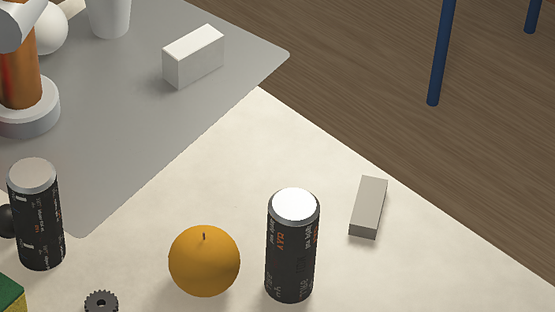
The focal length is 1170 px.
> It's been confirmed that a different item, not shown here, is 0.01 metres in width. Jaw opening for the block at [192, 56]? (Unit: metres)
0.06
